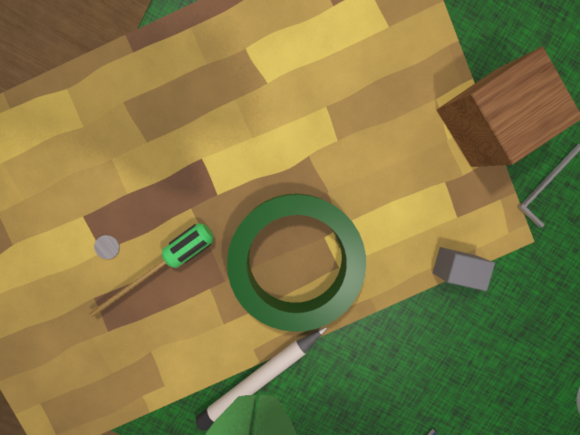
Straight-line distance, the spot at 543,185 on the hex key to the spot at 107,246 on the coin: 14 inches.
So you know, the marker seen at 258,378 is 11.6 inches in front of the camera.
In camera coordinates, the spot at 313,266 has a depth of 11.8 inches.
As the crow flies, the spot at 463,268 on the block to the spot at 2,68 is 55.6 inches.
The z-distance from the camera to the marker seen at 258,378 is 11.6 inches.
